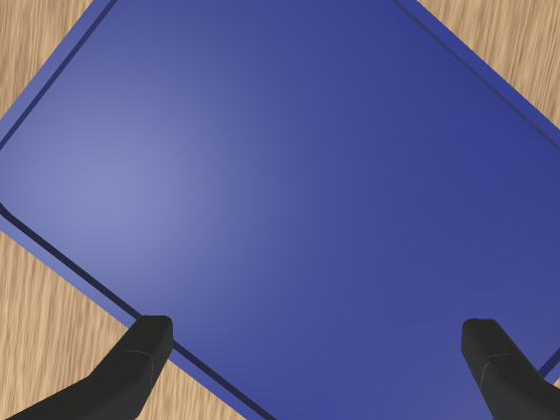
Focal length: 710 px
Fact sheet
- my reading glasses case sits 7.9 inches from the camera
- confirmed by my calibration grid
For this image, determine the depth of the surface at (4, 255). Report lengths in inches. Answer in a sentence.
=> The depth is 14.4 inches.
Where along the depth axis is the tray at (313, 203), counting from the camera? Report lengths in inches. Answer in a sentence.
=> That's 14 inches.
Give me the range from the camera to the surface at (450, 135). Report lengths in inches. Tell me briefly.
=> 13.7 inches.
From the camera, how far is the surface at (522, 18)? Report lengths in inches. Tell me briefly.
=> Close to 13.4 inches.
